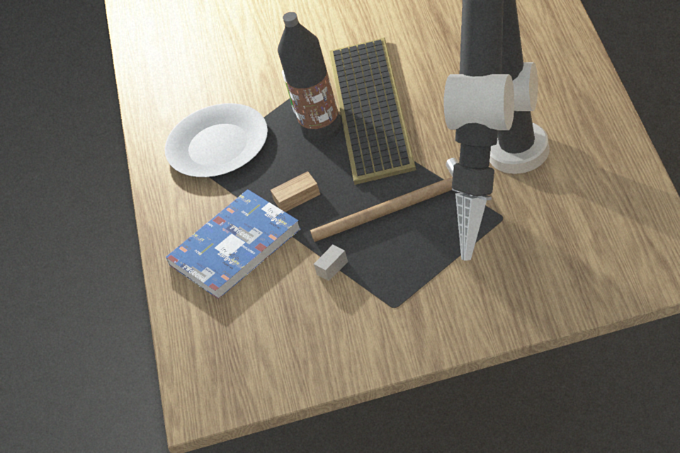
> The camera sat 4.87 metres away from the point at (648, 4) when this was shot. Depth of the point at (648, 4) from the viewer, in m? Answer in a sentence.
The camera is separated from the point at (648, 4) by 4.87 metres.
